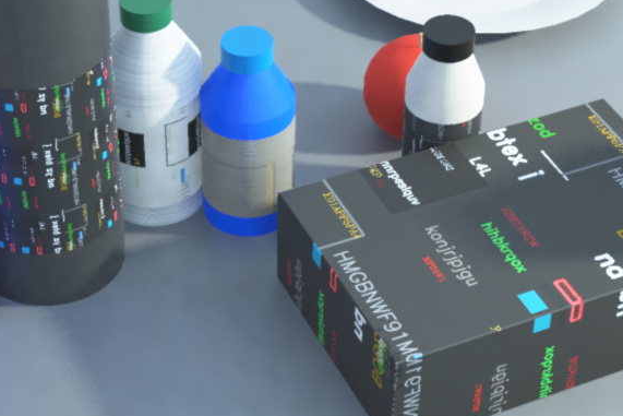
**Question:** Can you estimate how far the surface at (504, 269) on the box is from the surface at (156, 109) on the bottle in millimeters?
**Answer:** 221

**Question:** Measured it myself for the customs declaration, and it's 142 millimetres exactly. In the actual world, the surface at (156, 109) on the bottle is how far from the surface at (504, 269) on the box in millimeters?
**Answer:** 142

